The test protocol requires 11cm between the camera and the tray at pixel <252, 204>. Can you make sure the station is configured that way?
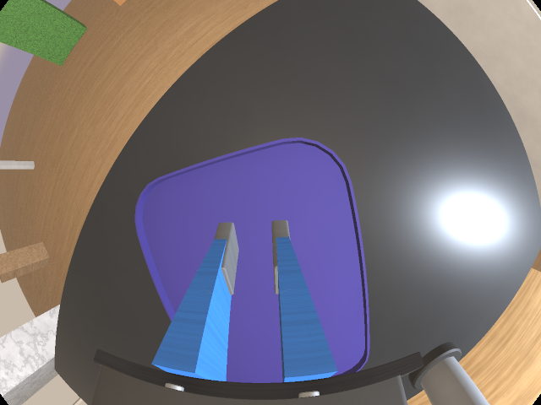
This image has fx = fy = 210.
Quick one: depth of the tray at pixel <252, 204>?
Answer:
17.3cm
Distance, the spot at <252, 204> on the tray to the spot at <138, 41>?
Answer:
148.9cm
